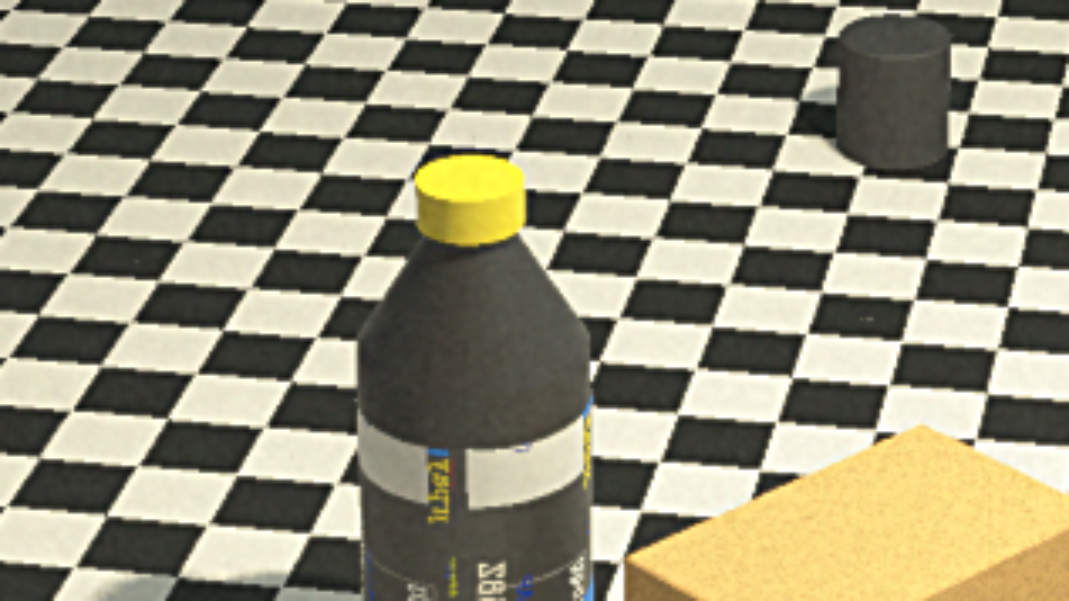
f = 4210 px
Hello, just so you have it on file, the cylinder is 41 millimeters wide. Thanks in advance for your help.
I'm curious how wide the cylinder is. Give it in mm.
41
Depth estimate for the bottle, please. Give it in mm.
1150
